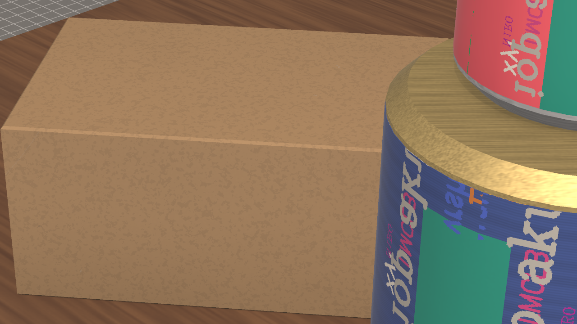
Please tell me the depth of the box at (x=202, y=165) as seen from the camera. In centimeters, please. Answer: 40.1cm
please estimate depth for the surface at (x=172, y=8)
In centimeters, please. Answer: 65cm
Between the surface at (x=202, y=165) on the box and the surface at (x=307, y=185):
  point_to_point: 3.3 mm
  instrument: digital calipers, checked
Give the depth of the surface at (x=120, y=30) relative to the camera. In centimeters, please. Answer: 46.7cm
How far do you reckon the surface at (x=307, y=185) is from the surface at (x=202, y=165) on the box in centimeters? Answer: That 3.3 mm doesn't fit this picture. I'd estimate 3.3cm.
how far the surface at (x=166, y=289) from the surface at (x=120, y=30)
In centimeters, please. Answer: 10.1cm
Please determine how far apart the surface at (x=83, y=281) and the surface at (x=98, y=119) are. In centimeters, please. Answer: 5.8cm
